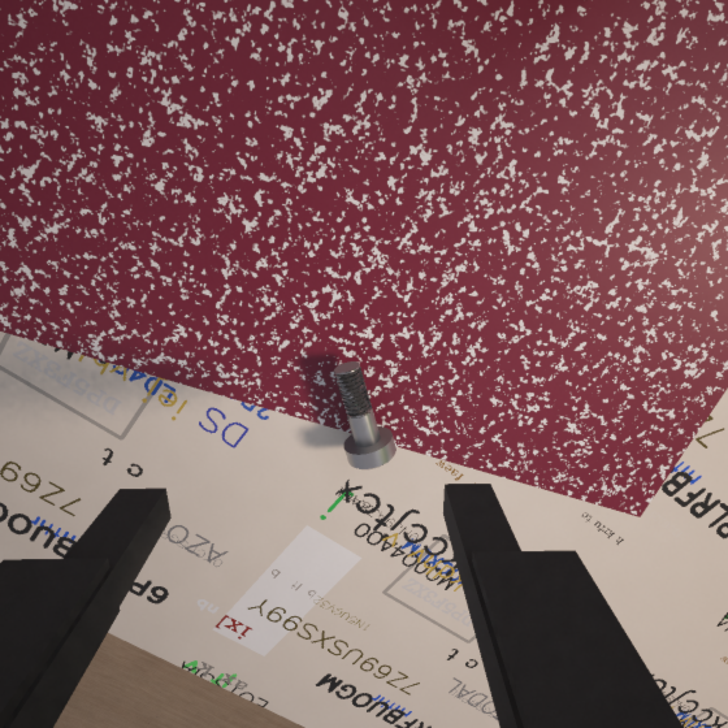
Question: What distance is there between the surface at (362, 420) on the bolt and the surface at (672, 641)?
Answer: 241 mm

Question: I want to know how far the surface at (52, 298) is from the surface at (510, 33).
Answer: 207 mm

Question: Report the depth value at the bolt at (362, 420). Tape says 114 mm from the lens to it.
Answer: 114 mm

